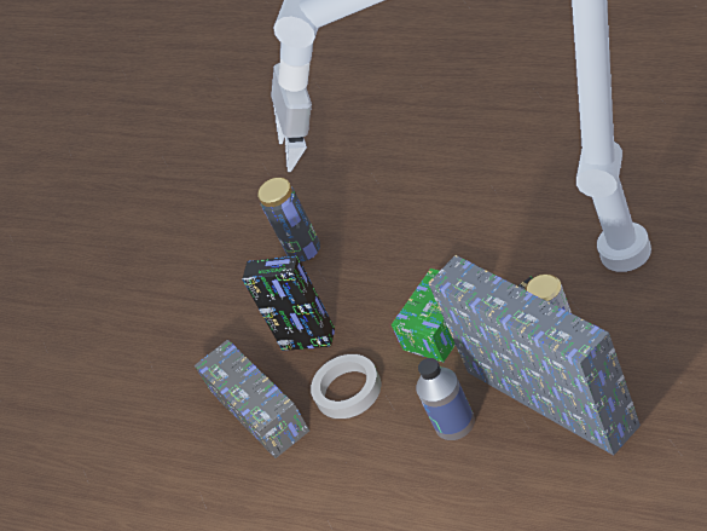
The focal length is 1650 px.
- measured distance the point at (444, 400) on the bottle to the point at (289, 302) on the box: 0.33 meters.
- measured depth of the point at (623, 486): 2.25 meters.
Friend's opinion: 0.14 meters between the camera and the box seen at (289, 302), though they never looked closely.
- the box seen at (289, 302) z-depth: 2.54 meters.
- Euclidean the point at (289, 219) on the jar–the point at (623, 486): 0.74 meters.
